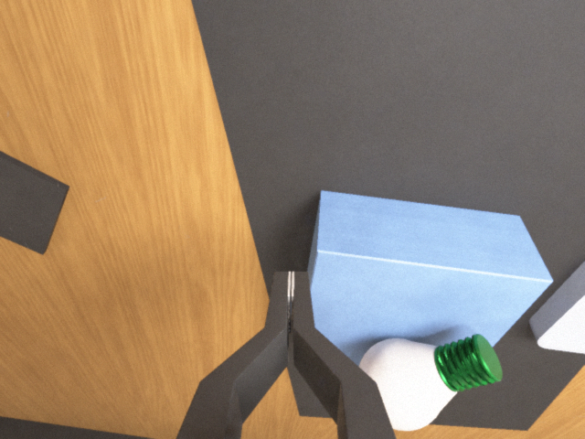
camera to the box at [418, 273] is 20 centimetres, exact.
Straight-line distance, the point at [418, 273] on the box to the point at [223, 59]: 15 centimetres.
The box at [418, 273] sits 20 centimetres from the camera.
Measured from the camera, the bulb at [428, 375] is 20.6 centimetres away.
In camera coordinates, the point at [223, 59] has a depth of 18.6 centimetres.
